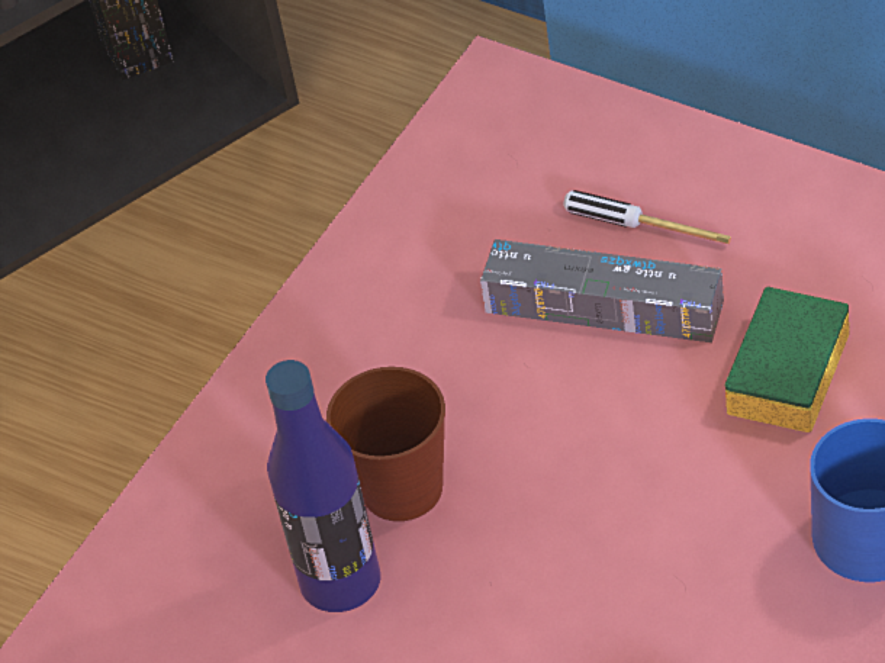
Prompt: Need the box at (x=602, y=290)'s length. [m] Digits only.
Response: 0.19

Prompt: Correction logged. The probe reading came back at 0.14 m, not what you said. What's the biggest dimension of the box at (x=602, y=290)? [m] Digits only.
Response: 0.14

